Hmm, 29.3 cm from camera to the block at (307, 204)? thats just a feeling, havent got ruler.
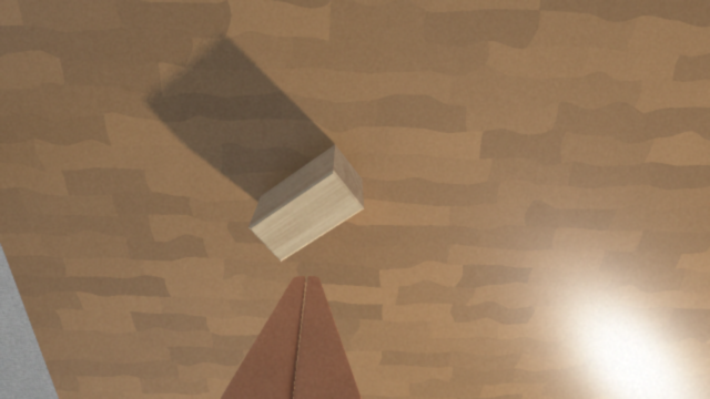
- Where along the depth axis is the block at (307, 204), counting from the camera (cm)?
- 25 cm
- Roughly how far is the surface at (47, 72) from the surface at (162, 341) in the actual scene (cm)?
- 21.4 cm
